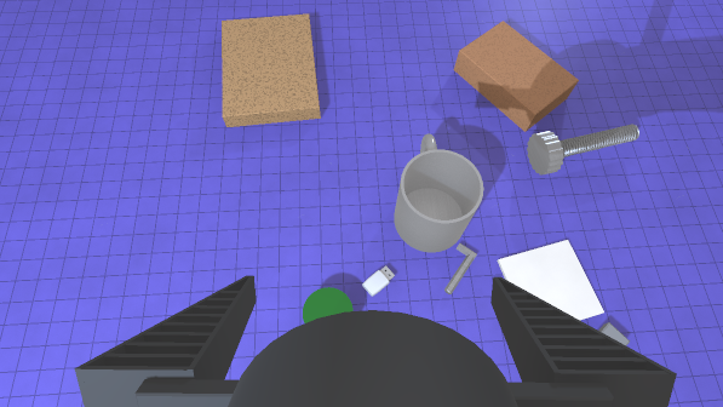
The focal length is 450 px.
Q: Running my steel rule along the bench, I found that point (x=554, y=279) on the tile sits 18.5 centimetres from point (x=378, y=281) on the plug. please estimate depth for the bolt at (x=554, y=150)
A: 49.3 centimetres
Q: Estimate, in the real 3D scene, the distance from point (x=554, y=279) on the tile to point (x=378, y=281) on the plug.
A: 18.5 centimetres
